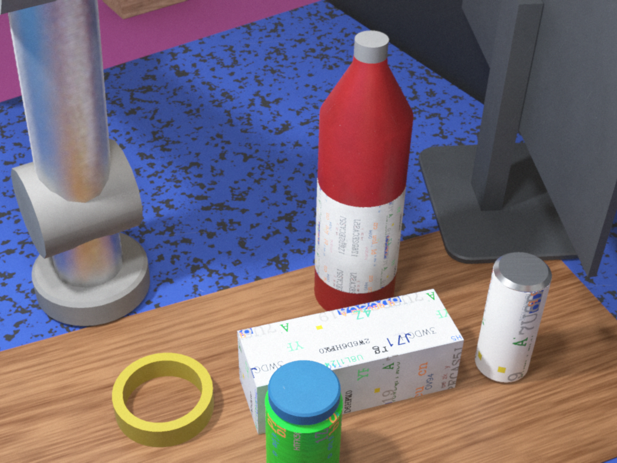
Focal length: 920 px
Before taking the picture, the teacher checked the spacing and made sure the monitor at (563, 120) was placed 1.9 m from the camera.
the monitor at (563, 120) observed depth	1.9 m
